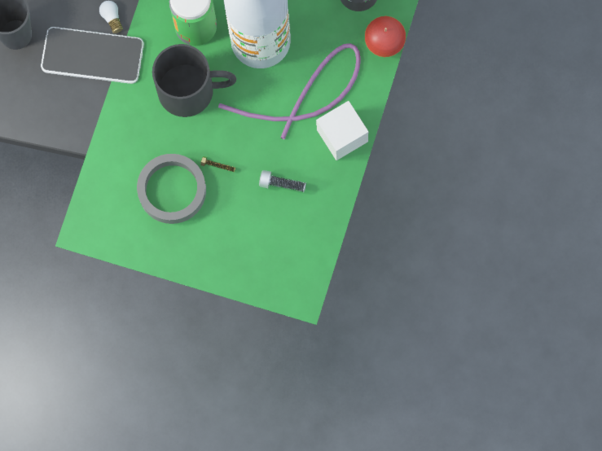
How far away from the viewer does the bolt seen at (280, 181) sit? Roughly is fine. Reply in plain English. 344 cm or so.
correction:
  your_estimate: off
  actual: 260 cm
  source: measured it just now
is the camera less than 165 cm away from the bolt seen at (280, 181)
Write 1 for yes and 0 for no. 0
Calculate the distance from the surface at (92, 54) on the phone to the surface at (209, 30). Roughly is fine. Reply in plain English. Straight line: 14 cm.
